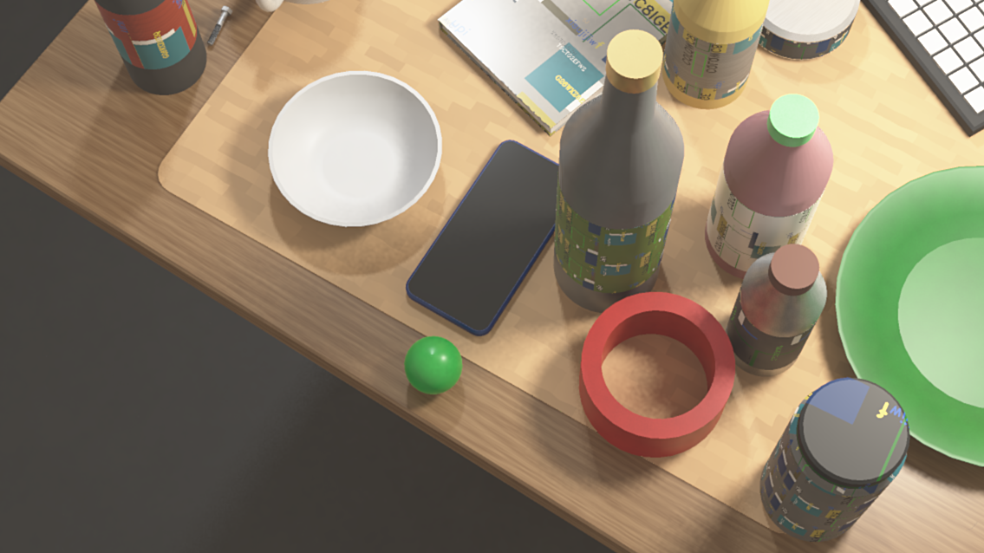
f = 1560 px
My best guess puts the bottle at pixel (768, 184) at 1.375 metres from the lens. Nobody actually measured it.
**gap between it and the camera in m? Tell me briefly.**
The bottle at pixel (768, 184) sits about 0.985 metres away.

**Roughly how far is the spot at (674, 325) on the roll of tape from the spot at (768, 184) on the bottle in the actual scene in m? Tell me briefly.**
That's roughly 0.139 metres.

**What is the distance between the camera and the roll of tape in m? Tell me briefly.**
The roll of tape sits about 1.073 metres away.

